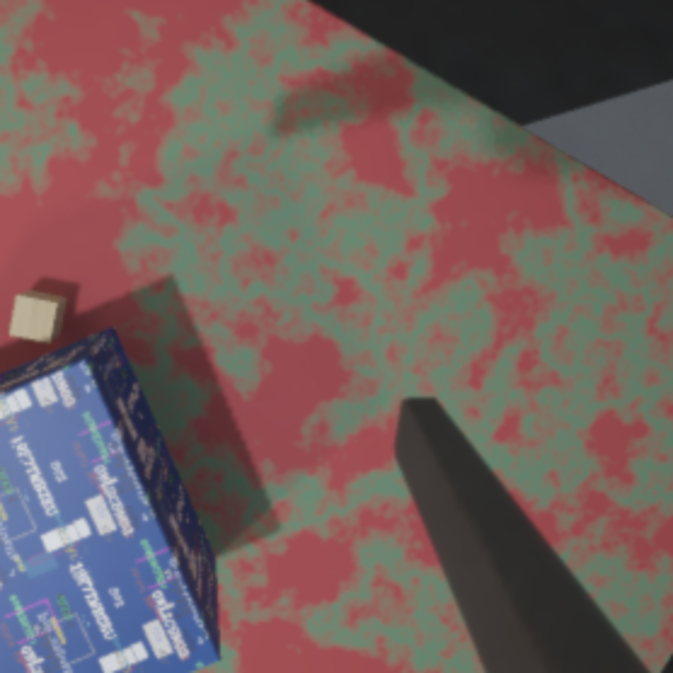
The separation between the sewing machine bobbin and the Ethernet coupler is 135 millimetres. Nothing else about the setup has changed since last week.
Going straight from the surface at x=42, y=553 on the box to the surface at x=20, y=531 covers 12 millimetres.
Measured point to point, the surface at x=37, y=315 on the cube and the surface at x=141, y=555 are 113 millimetres apart.
